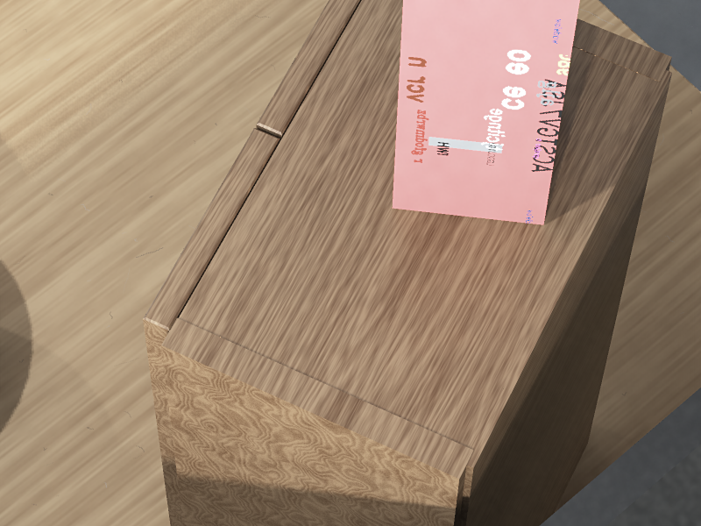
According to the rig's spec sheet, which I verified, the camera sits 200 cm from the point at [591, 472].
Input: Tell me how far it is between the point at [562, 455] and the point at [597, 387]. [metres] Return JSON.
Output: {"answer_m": 0.06}
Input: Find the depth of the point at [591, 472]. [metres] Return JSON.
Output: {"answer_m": 2}
